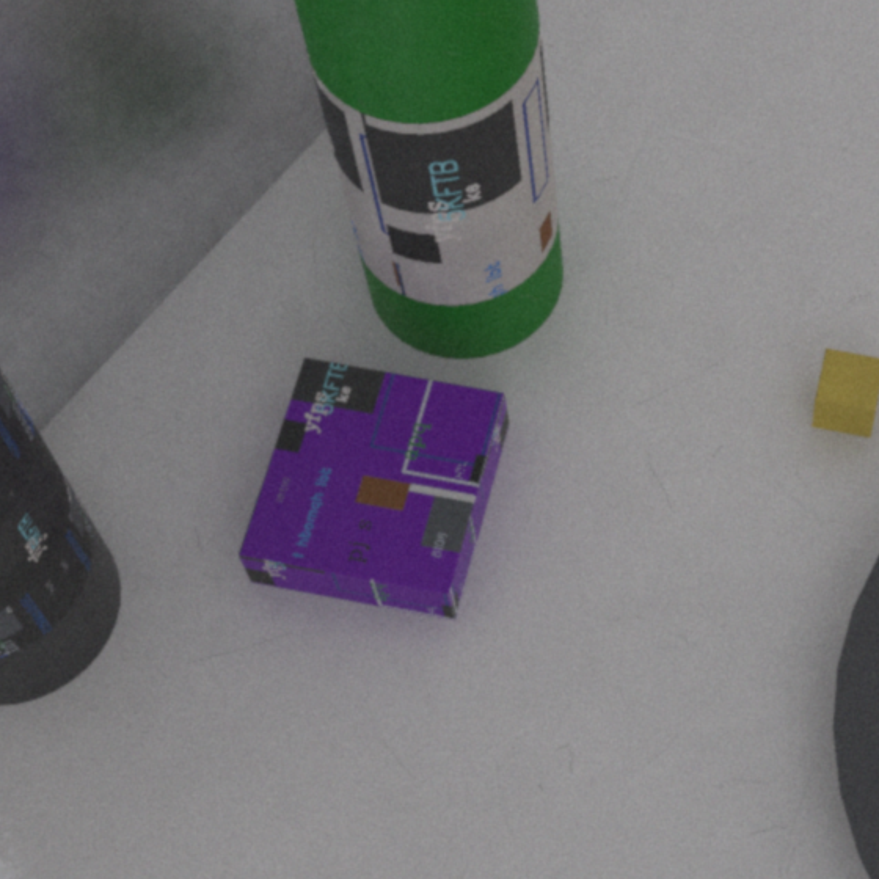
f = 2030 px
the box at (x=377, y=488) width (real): 7.9 centimeters
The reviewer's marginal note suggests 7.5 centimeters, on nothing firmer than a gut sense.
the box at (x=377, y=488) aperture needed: 7.9 centimeters
